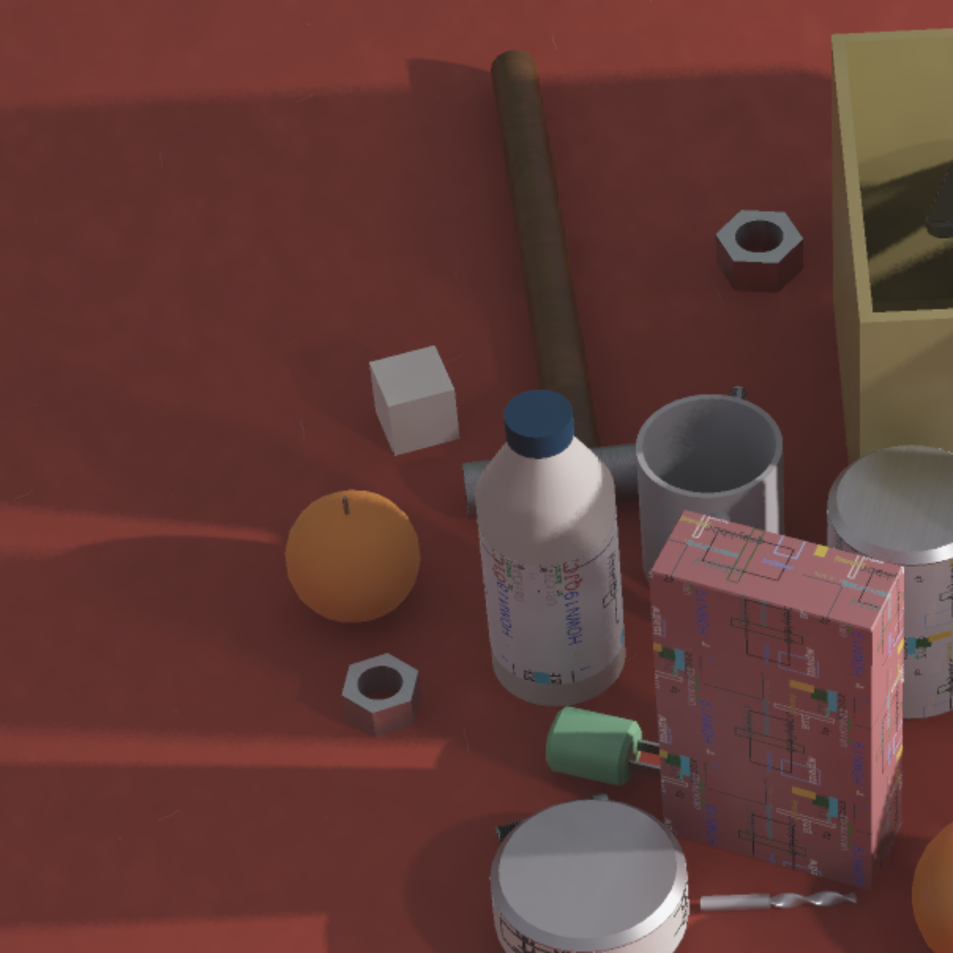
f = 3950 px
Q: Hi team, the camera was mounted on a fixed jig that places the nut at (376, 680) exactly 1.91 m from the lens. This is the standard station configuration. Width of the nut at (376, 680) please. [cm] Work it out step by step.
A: Distance from the camera = 191.0 cm (your figure)
Opposite edges: (344, 707), (419, 682)
Size in the image = √((419 - 344)² + (707 - 682)²) = 79 px
Actual size = distance from the camera × size in the image / focal length = 191.0 × 79 / 3950 = 3.8 cm
